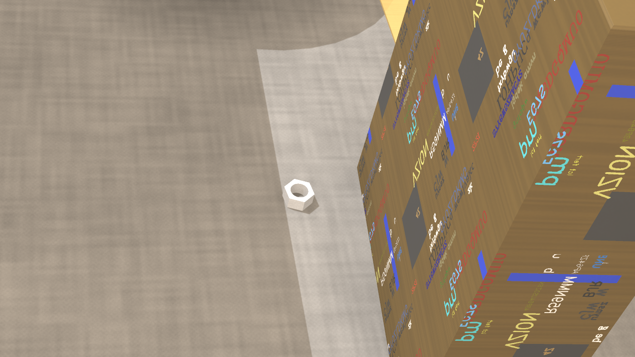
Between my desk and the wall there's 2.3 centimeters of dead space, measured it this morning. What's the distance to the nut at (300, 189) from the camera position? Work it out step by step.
Physical span: about 1.4 cm
Edges: (283, 191), (313, 198)
Span in pixels = sqrt((313 - 283)^2 + (198 - 191)^2) = 31 px
Focal length: about 1020 px
Depth = focal length * physical span / span in pixels = 1020 * 1.4 / 31 = 46.1 cm
